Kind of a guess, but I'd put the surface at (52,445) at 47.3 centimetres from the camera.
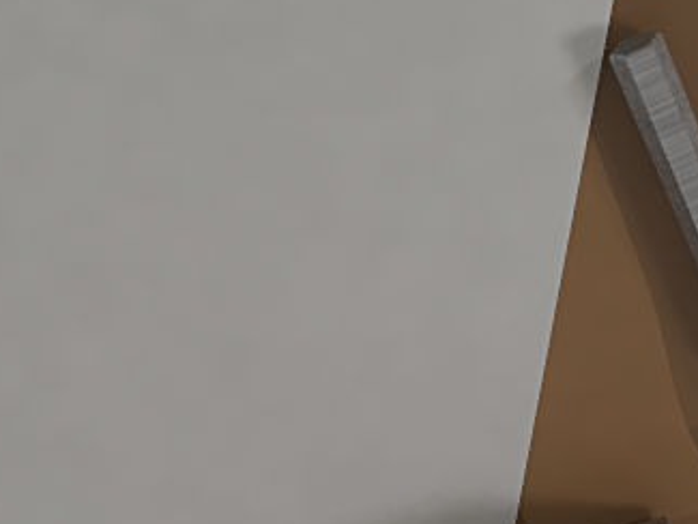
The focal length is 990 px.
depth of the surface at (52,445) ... 16.6 centimetres.
